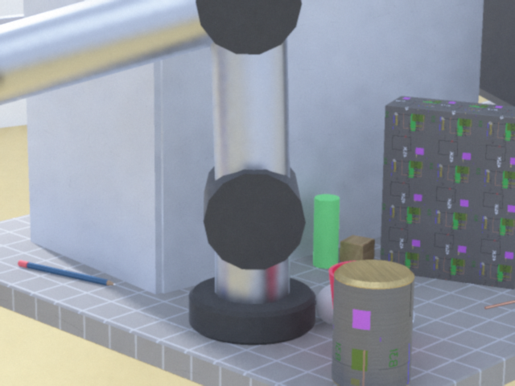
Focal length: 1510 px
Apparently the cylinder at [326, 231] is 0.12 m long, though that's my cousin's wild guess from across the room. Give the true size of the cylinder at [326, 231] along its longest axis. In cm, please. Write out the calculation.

Distance ≈ 173.4 cm
Edge pixels: (325, 268), (327, 195)
Size in pixels = √((327 − 325)² + (268 − 195)²) = 73 px
Real size = distance × size in pixels / focal length = 173.4 × 73 / 1510 = 8.4 cm
